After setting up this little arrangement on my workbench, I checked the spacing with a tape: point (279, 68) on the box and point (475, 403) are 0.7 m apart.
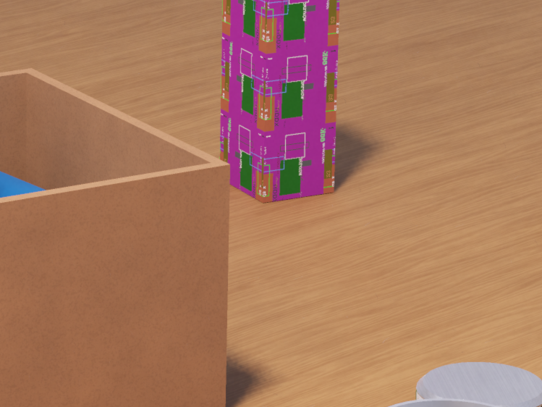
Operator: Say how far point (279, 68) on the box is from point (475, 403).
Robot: 0.7 m
